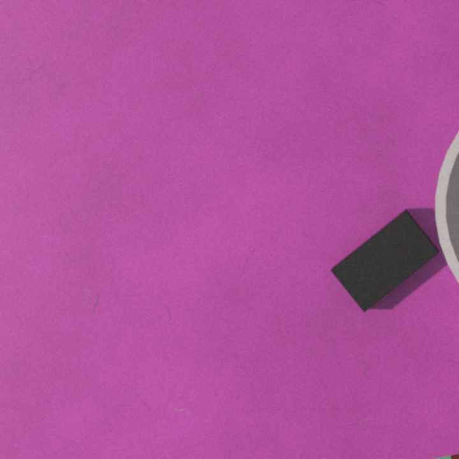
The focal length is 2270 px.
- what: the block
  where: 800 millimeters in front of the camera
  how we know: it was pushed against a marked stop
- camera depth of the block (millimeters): 800
